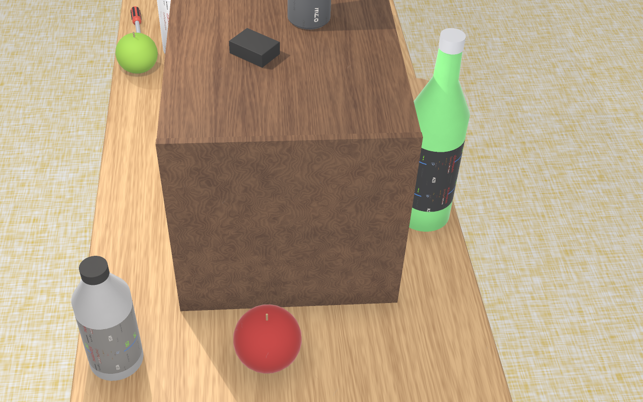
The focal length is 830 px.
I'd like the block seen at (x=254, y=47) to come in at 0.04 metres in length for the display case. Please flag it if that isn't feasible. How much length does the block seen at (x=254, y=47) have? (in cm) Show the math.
Distance ≈ 95.7 cm
Edge pixels: (233, 38), (276, 57)
Size in pixels = √((276 - 233)² + (57 - 38)²) = 47 px
True size = distance × size in pixels / focal length = 95.7 × 47 / 830 = 5.4 cm
